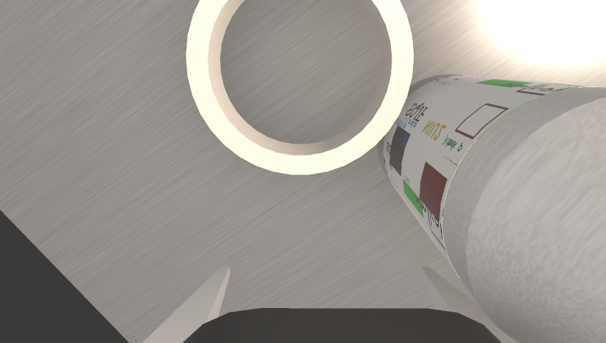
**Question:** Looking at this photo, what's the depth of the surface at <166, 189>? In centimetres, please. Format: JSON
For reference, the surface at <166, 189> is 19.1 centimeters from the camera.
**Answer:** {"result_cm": 19.1}

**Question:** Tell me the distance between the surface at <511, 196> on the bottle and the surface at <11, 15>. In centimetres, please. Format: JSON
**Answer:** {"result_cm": 20.9}

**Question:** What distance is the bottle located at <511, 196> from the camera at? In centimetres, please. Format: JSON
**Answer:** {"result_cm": 7.5}

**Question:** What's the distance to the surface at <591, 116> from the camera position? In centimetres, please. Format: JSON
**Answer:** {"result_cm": 7.2}

